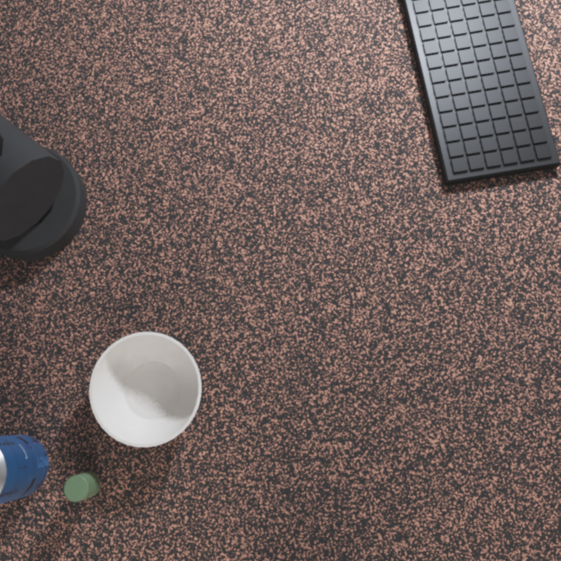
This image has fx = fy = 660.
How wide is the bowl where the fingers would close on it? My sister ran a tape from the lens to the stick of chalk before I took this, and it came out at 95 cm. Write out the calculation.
Depth ≈ 69.7 cm
Endpoints: (89, 389), (201, 389)
Span in pixels = 201 - 89 = 112 px
Real span = depth · span in pixels / focal length = 69.7 · 112 / 660 = 11.8 cm
